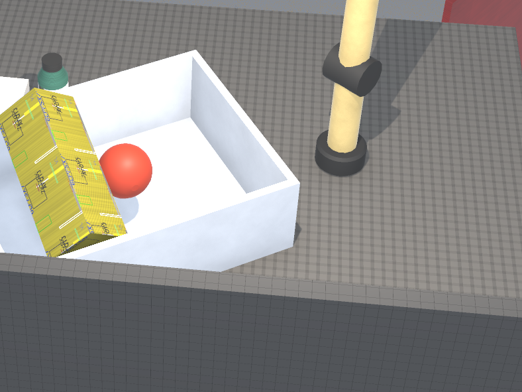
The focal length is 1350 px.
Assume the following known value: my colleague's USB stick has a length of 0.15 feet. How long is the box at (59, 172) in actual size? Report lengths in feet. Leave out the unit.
0.7
